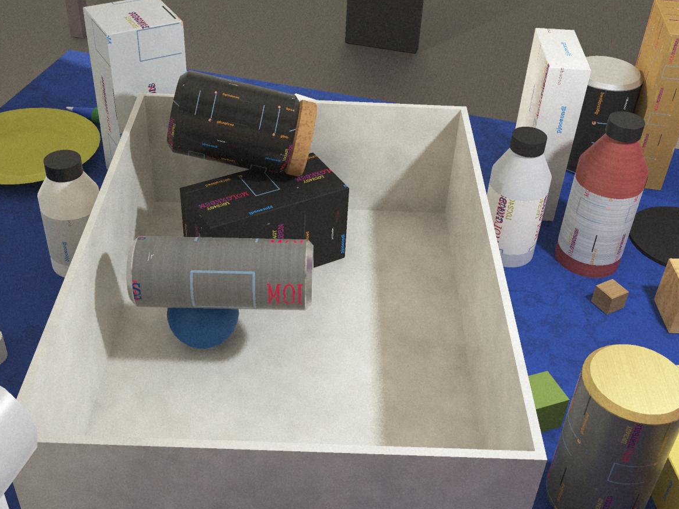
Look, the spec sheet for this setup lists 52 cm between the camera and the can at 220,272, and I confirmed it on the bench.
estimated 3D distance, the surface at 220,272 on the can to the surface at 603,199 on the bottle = 29.2 cm
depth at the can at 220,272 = 52 cm
